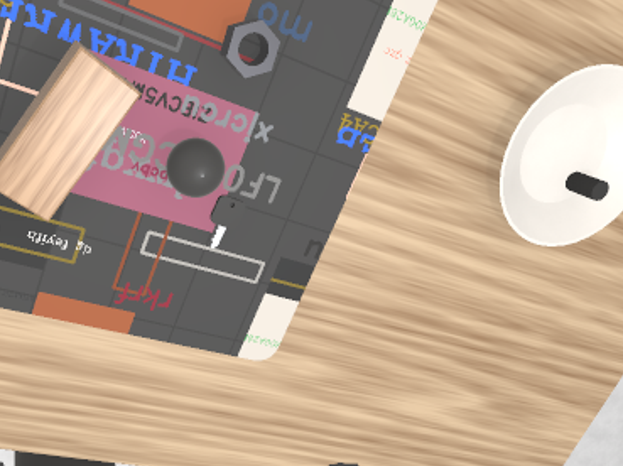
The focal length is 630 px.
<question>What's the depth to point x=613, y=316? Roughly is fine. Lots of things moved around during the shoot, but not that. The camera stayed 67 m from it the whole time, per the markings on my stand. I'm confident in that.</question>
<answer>About 67 centimeters, going by the photo. Is 67 m a typo?</answer>
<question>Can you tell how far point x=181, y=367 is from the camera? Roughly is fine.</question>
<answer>~50 centimeters</answer>
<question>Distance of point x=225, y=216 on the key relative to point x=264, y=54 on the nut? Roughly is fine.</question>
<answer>~12 centimeters</answer>
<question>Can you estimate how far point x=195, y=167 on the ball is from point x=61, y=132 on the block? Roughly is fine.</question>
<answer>~9 centimeters</answer>
